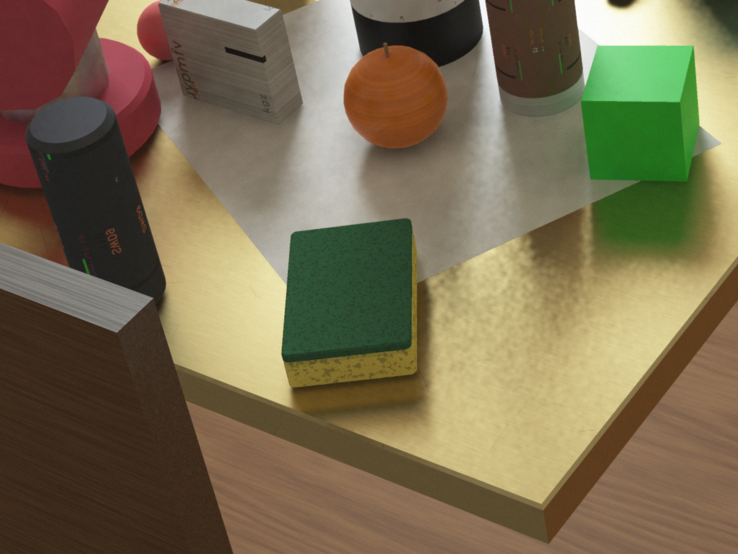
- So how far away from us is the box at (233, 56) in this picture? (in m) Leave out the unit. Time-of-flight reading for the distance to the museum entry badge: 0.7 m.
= 1.308
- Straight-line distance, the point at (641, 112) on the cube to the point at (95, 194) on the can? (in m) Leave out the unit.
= 0.327
